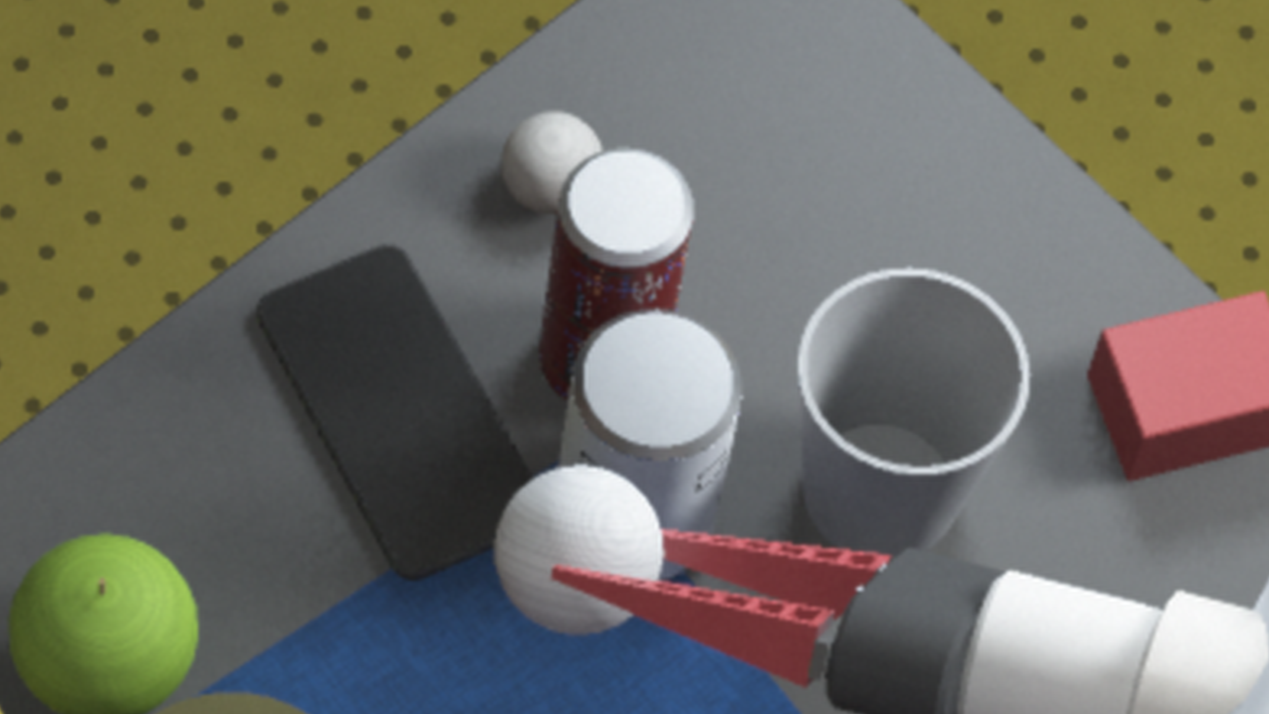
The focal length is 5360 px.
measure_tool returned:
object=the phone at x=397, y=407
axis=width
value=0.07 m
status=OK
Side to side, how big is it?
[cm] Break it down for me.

Actual size = 7.0 cm (your figure)
No estimate is needed, so the answer is 7.0 cm.
